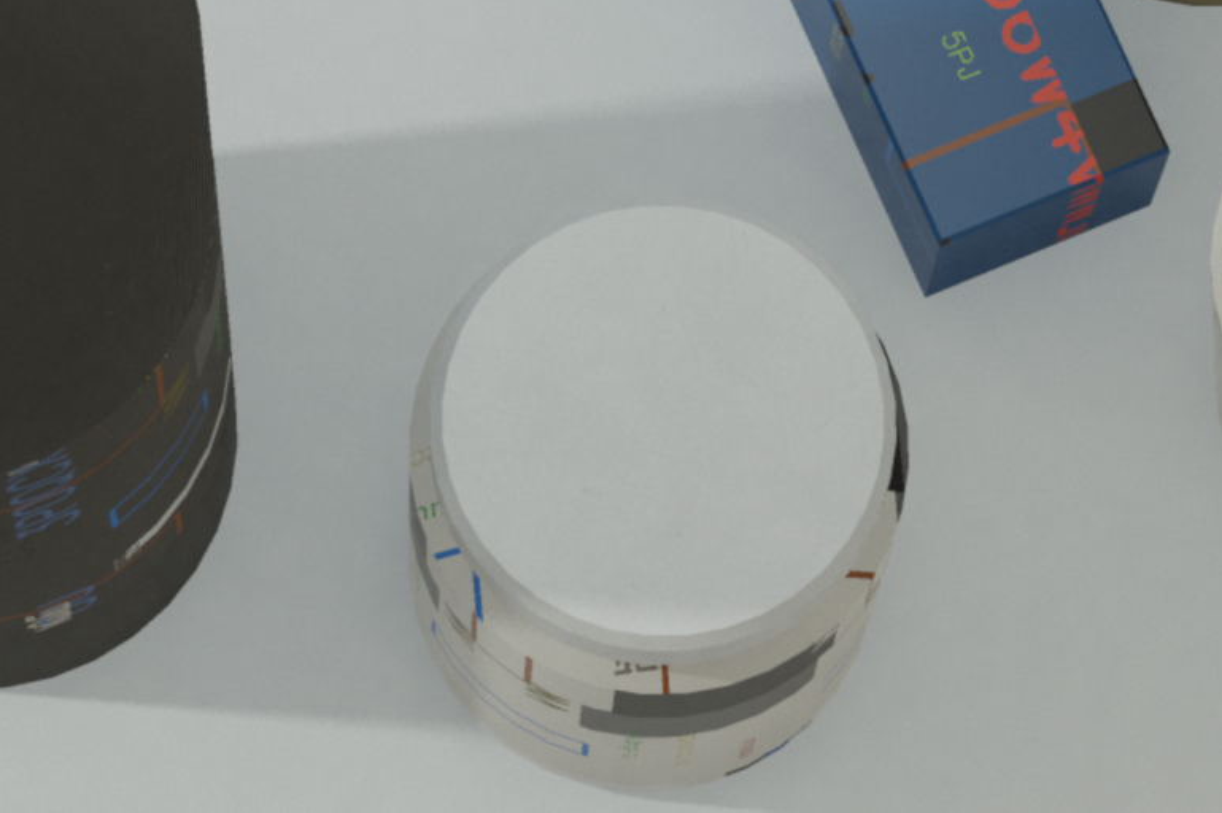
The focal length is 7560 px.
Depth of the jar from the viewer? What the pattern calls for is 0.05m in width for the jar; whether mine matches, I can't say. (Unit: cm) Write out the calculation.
Physical span ≈ 7.7 cm
Endpoints: (409, 493), (904, 493)
Apparent span = 904 − 409 = 495 px
Depth = focal length × physical span ÷ apparent span = 7560 × 7.7 ÷ 495 = 117.6 cm
